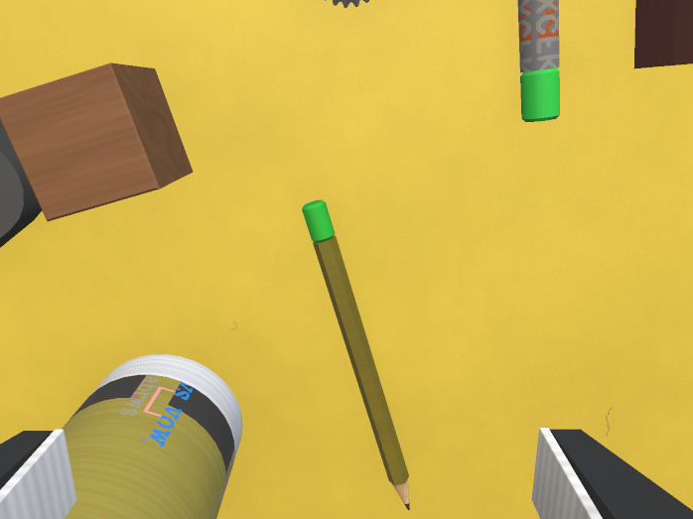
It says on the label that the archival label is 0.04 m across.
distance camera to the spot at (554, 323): 0.193 m
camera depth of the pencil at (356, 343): 0.187 m
